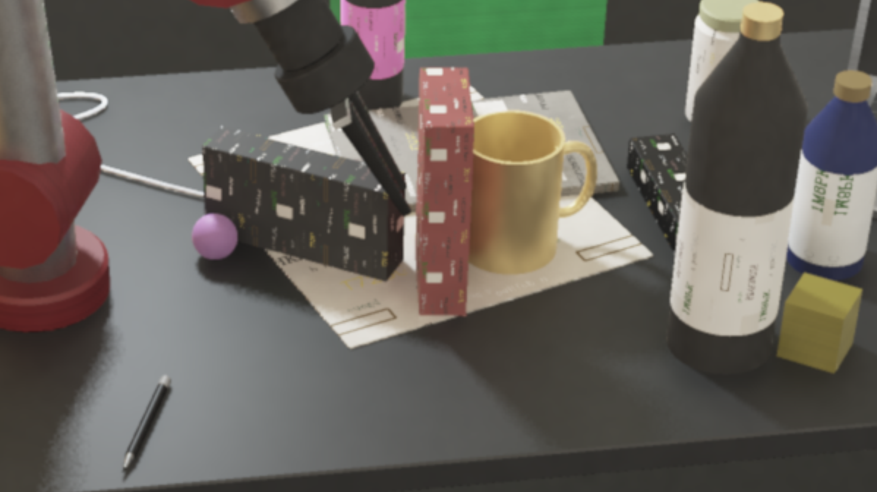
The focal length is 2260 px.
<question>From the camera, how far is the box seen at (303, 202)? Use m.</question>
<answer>It's roughly 1.95m from the lens.</answer>
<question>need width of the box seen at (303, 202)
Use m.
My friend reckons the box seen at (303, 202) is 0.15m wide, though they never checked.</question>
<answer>It measures about 0.1m.</answer>
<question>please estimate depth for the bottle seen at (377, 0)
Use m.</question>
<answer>About 2.1m from the camera.</answer>
